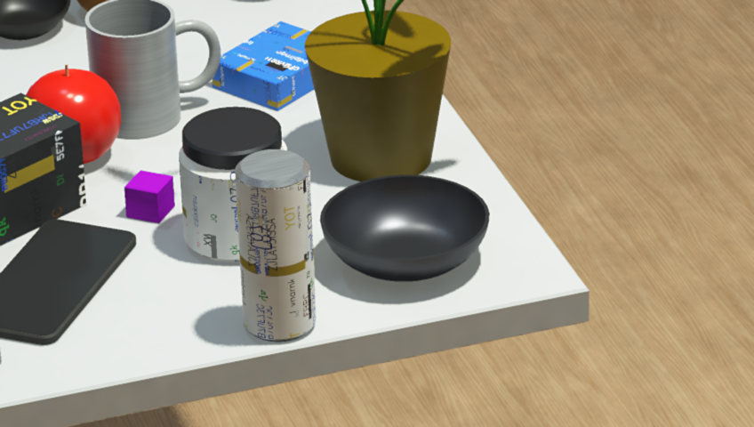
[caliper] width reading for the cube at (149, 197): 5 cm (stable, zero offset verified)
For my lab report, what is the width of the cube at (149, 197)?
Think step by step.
Actual size = 5.0 cm (as stated)
So the width is 5.0 cm.
